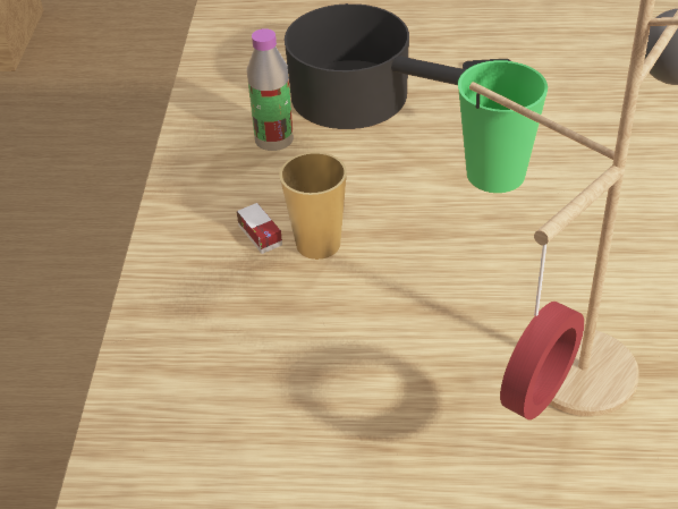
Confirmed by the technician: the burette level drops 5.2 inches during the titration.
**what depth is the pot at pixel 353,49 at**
61.7 inches

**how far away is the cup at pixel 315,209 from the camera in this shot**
47.9 inches

